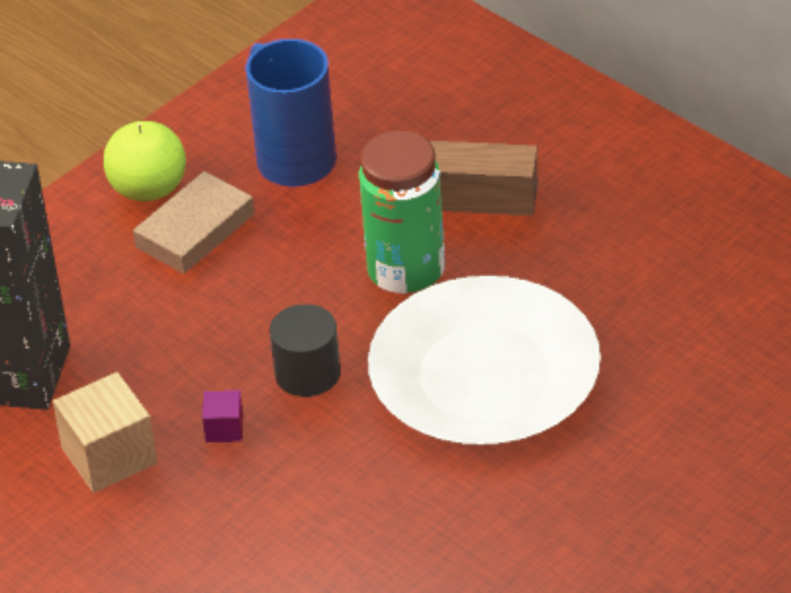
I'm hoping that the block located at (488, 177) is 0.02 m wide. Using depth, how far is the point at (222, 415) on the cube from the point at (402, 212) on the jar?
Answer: I get 0.22 m.
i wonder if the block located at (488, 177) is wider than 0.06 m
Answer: yep
